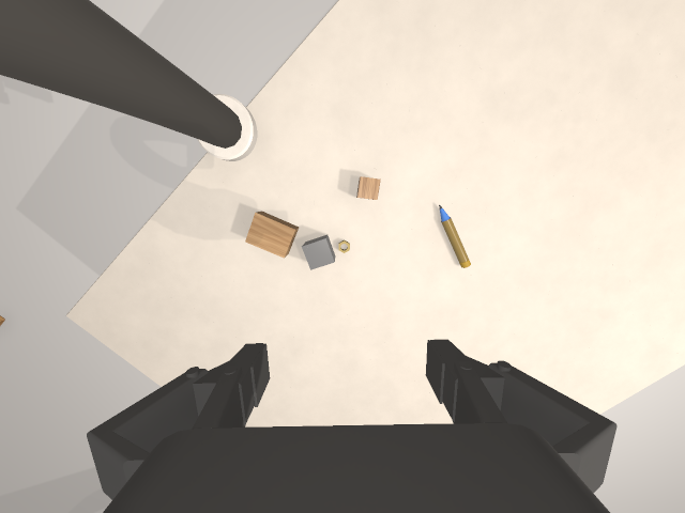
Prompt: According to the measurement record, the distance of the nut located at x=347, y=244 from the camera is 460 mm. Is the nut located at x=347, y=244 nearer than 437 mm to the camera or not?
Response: No

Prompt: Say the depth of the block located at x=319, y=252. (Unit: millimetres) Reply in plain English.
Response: The camera is 428 mm from the block located at x=319, y=252.

